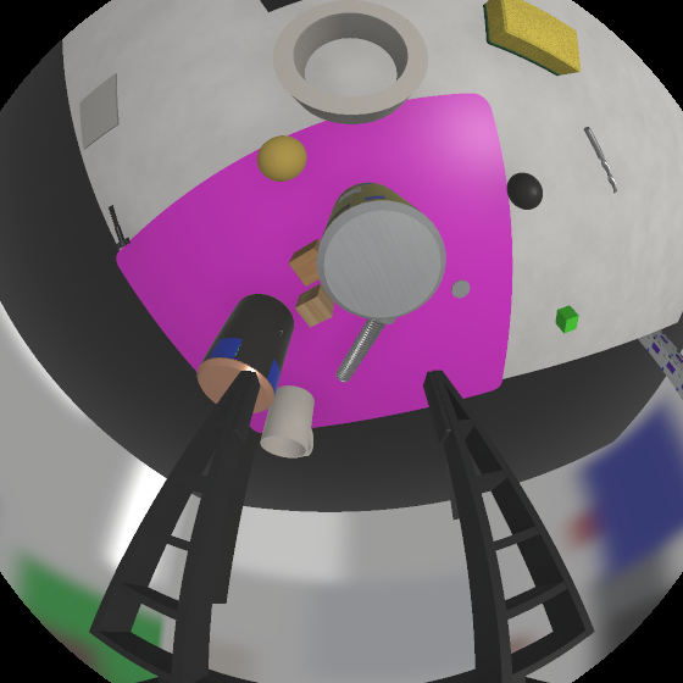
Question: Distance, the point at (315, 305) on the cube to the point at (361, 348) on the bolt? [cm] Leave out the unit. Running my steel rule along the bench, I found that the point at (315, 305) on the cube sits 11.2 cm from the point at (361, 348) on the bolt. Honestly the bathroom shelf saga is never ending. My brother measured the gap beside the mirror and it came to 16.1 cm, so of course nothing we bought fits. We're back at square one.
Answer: 11.2

